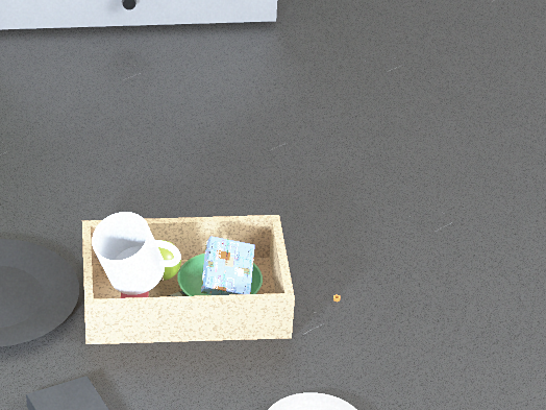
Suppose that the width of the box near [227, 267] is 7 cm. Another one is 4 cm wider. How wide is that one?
It works out to 11 cm.
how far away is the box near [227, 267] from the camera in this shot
That's 240 cm.
